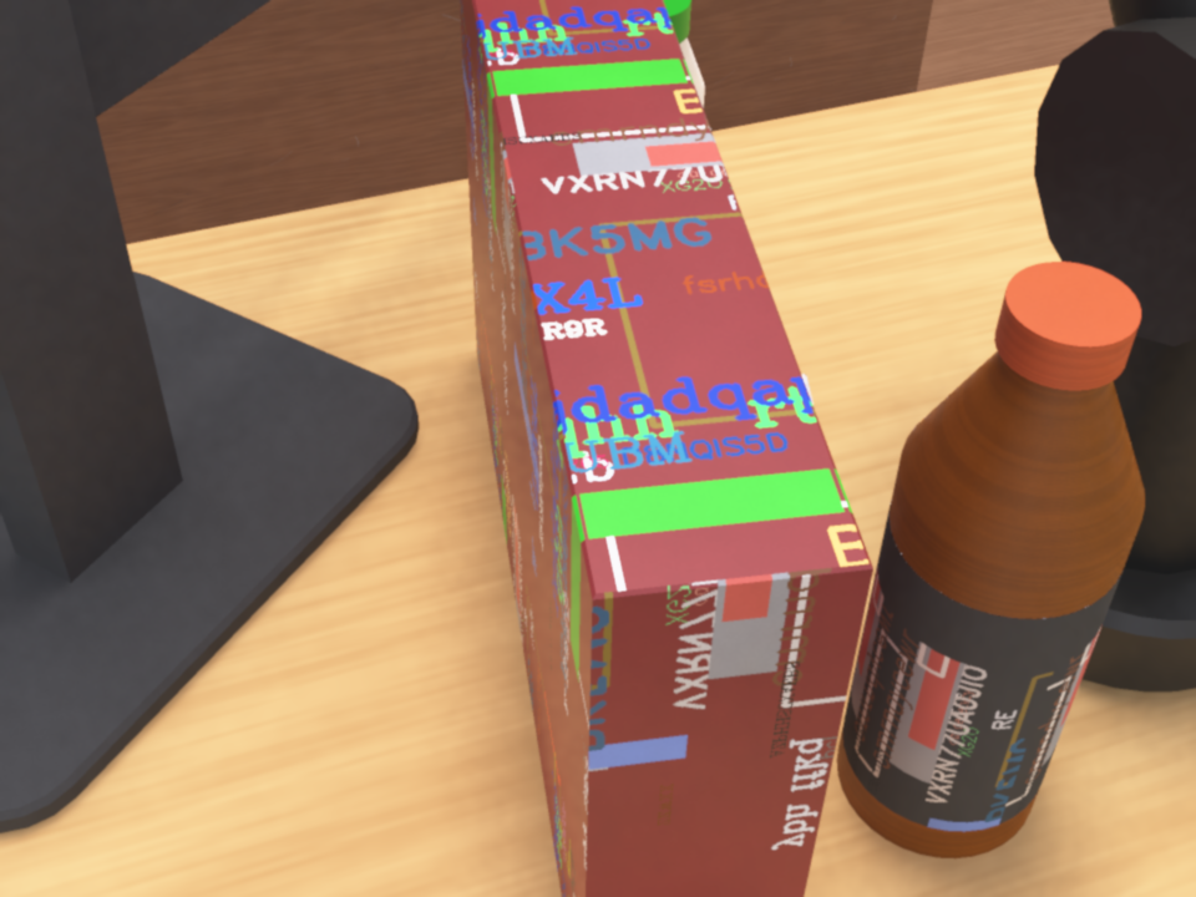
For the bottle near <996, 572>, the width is 5.8 centimeters.
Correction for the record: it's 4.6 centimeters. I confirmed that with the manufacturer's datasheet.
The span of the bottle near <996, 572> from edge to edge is 4.6 centimeters.
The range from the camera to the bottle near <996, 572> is 29.9 centimeters.
